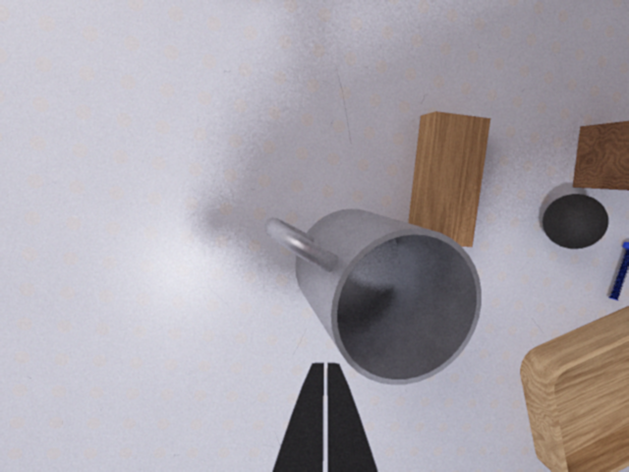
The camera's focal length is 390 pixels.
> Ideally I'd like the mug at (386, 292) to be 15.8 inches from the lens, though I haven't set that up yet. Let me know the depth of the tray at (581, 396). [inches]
14.2 inches or so.
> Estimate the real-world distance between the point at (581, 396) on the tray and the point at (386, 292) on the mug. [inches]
It's about 8.9 inches.
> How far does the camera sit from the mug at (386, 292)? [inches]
The camera is 11.7 inches from the mug at (386, 292).
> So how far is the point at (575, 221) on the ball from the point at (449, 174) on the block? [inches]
4 inches or so.
